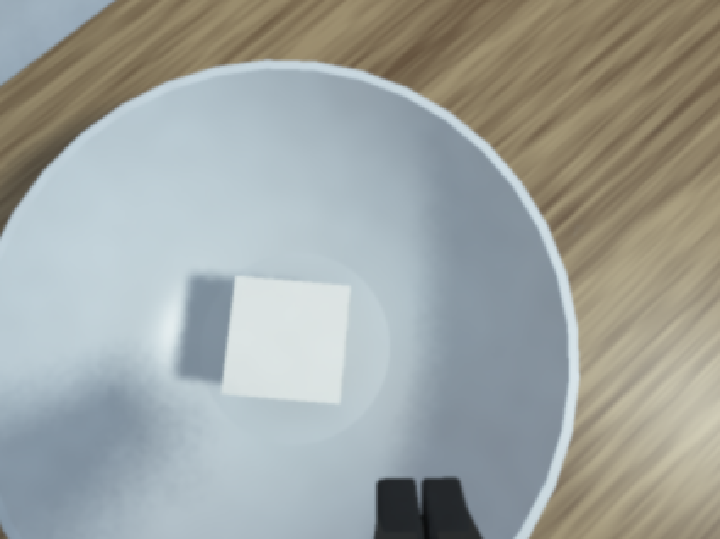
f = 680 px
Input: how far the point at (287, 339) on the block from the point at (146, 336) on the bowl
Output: about 6.6 cm
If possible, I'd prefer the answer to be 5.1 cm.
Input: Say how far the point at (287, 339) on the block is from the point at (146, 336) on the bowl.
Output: about 6.6 cm
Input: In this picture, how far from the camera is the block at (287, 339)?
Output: about 23.6 cm
